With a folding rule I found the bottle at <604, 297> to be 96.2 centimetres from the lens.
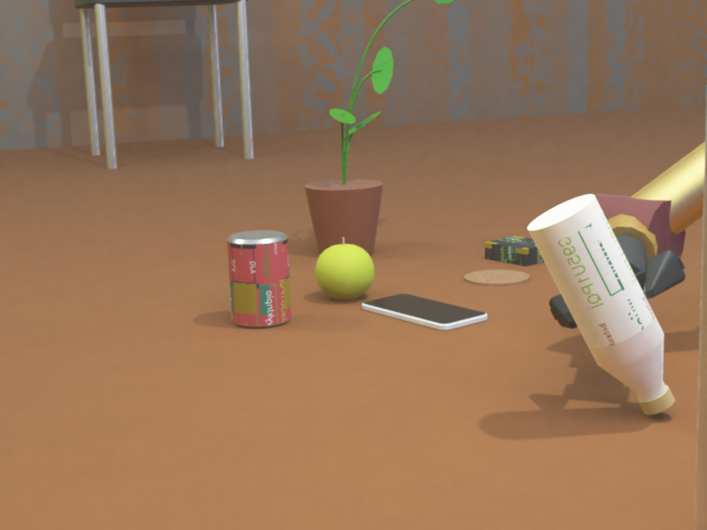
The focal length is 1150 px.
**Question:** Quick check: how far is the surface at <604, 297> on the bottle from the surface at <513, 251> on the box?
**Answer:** It comes to 69.9 centimetres.

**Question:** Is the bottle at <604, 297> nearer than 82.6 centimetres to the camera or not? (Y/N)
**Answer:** N

